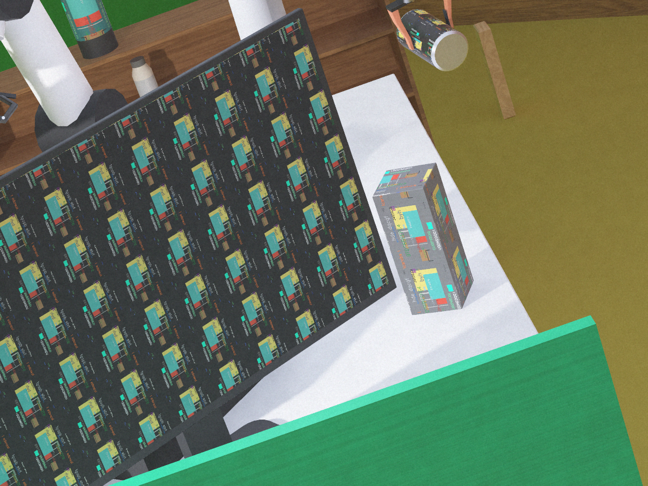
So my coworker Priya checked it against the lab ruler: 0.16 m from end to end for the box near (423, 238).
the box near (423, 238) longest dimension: 0.16 m
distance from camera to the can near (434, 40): 2.38 m
